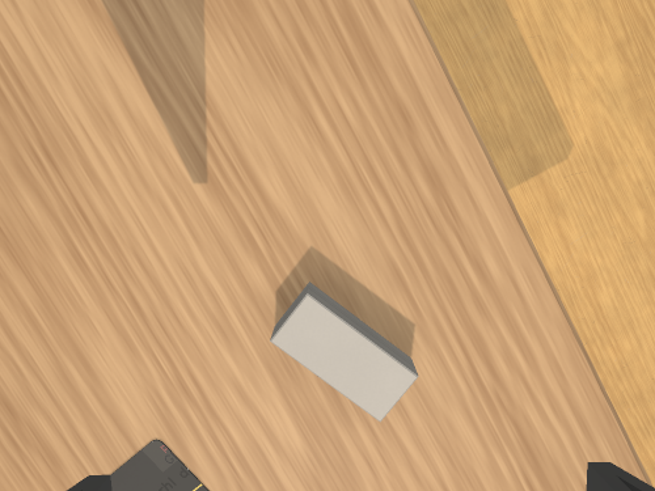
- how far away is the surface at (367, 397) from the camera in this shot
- around 0.187 metres
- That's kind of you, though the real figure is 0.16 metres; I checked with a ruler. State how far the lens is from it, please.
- 0.16 metres
